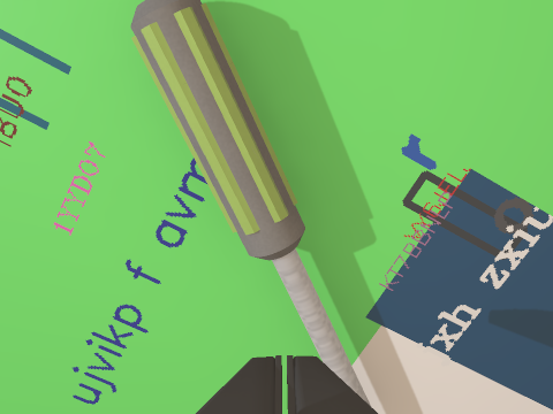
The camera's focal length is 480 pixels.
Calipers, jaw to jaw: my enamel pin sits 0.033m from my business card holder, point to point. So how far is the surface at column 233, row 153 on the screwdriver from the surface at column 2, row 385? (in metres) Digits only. 0.11
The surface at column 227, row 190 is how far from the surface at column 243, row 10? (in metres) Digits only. 0.04
